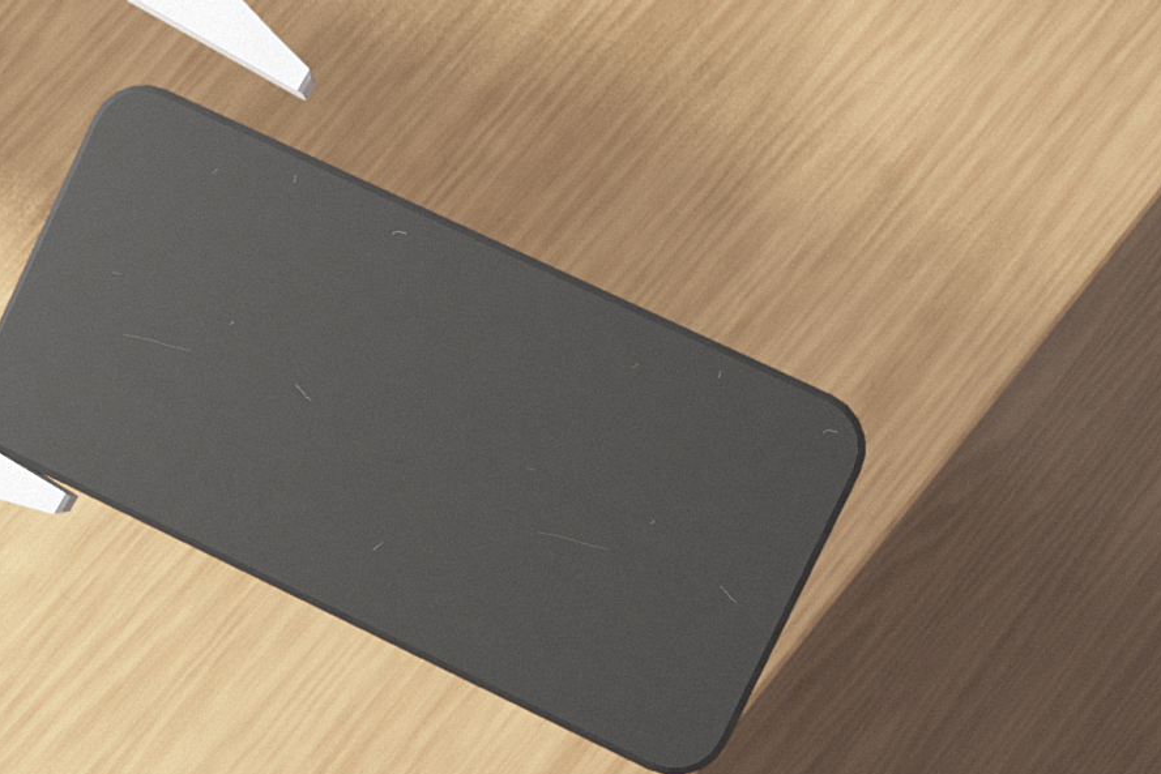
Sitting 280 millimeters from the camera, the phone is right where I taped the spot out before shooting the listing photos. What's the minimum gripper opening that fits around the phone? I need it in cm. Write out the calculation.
Depth ≈ 28.0 cm, as given
Edge pixels: (322, 610), (502, 243)
Size in the image = √((502 − 322)² + (610 − 243)²) = 409 px
Focal length ≈ 1960 px
Physical size = depth × size in the image ÷ focal length = 28.0 × 409 ÷ 1960 = 5.8 cm
